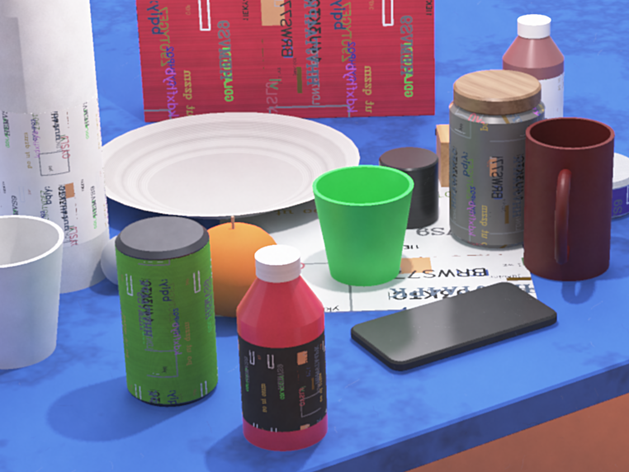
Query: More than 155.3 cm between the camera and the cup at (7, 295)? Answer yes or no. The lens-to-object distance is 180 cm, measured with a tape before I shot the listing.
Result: yes
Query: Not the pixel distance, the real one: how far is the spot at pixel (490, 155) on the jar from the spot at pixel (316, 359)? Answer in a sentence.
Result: It comes to 45.3 cm.
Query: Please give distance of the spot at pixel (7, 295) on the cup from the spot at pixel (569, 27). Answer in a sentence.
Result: I get 128.8 cm.
